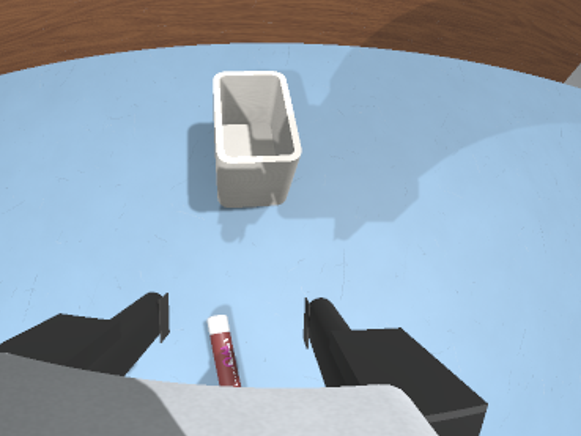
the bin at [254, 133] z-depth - 33 centimeters.
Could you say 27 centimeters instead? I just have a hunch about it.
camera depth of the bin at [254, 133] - 33 centimeters.
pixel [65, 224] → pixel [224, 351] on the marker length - 17 centimeters.
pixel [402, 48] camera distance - 60 centimeters.
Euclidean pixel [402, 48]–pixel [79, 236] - 61 centimeters.
